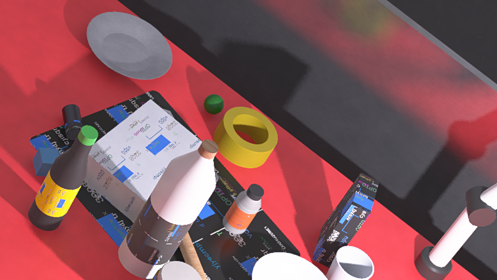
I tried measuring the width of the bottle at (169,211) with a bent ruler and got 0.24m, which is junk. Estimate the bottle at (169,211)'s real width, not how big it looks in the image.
0.09m.
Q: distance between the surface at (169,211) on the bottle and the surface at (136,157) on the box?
0.25m.
